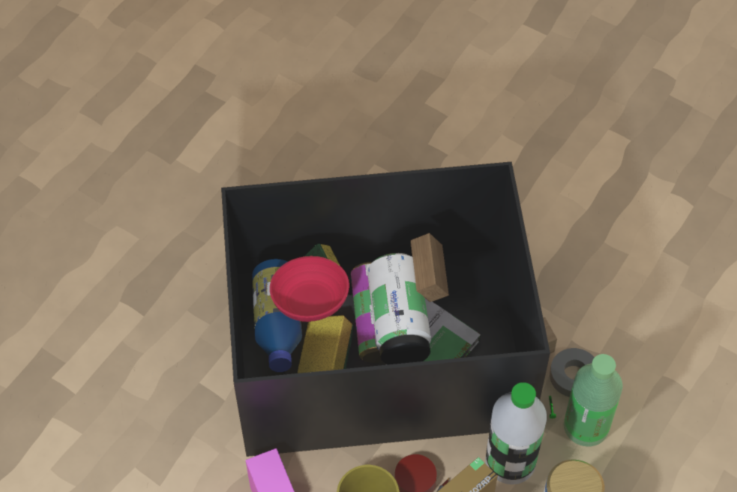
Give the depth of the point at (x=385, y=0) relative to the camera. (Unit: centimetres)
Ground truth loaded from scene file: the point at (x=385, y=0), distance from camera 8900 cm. About 243 cm, going by the photo. Is 8900 cm a typo?
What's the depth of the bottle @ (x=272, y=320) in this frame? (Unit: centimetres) 193 cm
